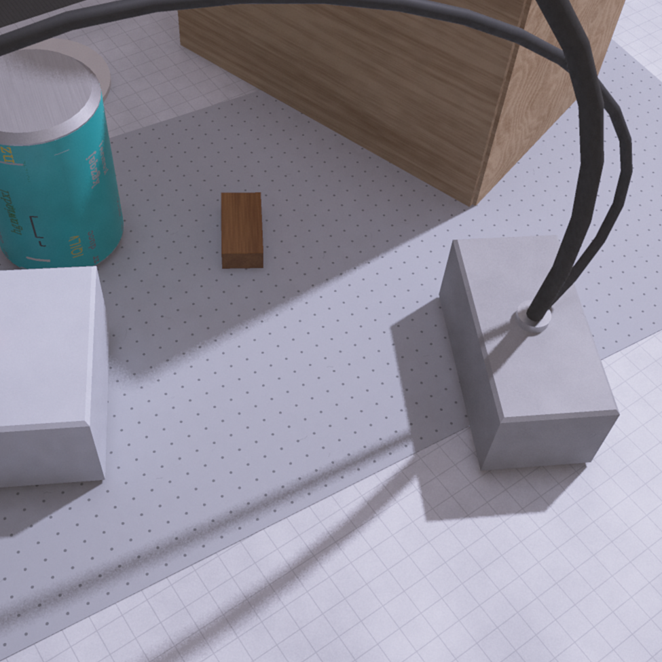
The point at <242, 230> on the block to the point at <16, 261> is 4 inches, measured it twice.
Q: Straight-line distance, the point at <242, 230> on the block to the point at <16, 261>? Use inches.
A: 4 inches.
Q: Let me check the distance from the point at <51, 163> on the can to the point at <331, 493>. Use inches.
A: ~6.7 inches.
